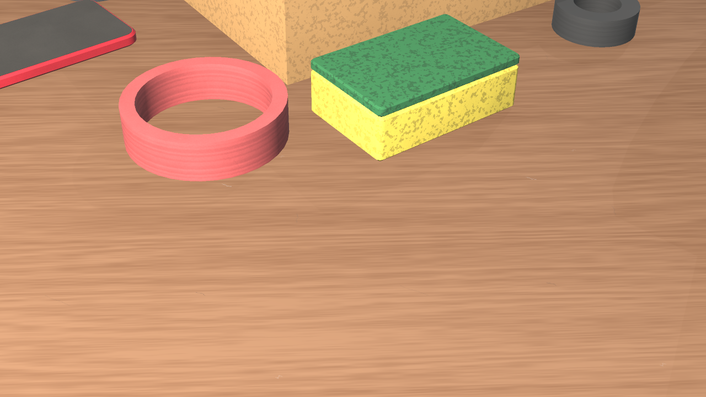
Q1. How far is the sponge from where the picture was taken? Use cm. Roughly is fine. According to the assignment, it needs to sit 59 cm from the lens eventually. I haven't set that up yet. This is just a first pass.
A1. Roughly 53 cm from the viewpoint.

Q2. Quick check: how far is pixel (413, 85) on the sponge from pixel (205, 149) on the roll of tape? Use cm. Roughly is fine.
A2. Roughly 12 cm.

